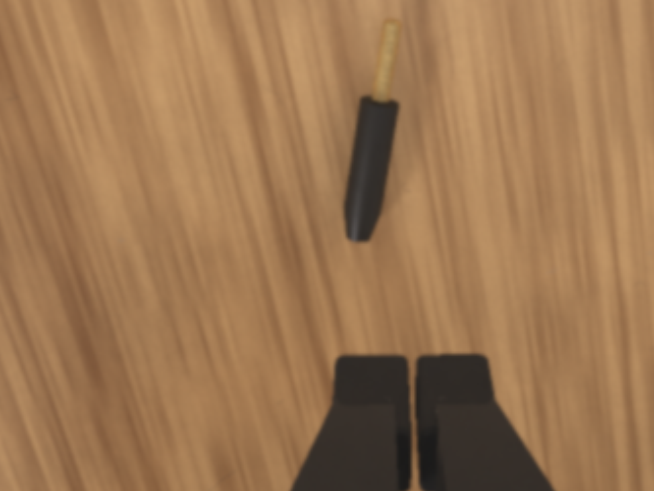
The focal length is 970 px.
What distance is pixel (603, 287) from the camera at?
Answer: 9.3 inches
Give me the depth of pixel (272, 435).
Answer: 9.8 inches
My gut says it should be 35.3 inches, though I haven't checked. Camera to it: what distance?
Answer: 9.8 inches
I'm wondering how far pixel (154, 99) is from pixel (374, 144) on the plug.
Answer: 1.9 inches
